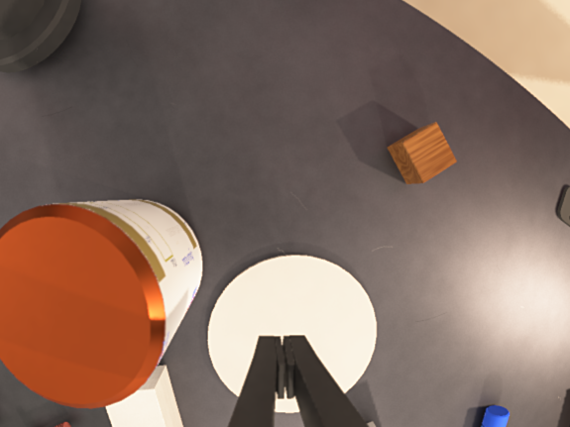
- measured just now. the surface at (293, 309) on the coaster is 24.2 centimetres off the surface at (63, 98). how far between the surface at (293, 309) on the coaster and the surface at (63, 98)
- 24.2 centimetres
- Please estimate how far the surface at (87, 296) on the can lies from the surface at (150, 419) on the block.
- about 15.3 centimetres
